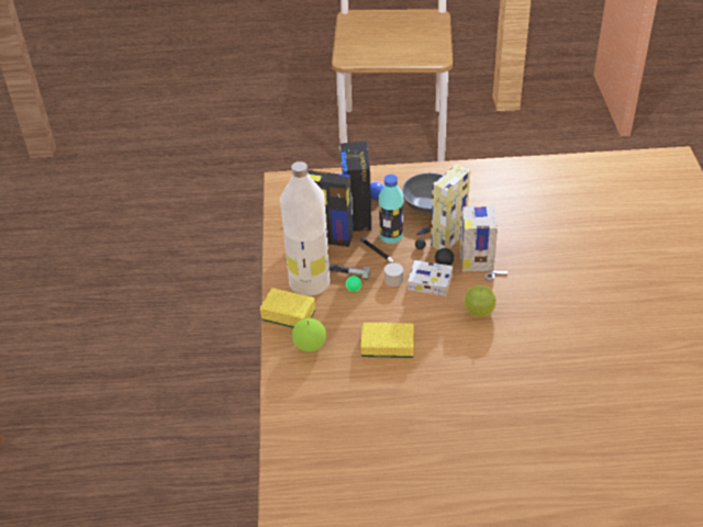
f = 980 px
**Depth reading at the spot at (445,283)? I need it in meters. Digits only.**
2.05

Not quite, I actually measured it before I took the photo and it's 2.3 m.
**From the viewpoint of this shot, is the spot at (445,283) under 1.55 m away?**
nope

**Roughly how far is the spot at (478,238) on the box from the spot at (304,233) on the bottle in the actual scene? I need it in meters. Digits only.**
0.42

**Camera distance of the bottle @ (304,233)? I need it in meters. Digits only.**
2.19

